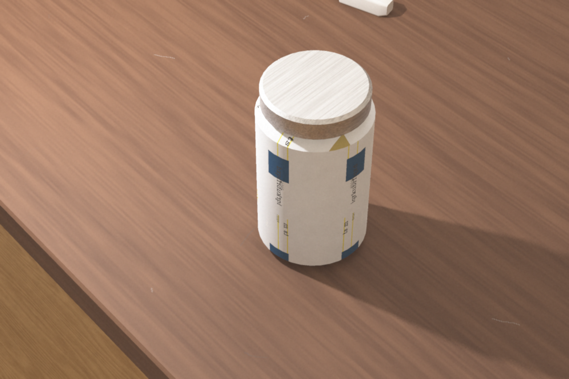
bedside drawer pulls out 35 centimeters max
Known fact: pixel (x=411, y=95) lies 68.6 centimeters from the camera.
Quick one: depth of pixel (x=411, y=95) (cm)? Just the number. 68.6
